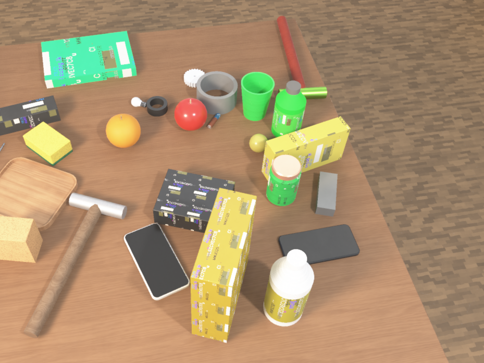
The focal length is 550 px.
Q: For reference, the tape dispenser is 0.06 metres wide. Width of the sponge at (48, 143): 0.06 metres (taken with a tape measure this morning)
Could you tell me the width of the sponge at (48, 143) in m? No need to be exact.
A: 0.06 metres
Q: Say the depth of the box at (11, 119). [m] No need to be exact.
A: 1.12 metres from the camera.
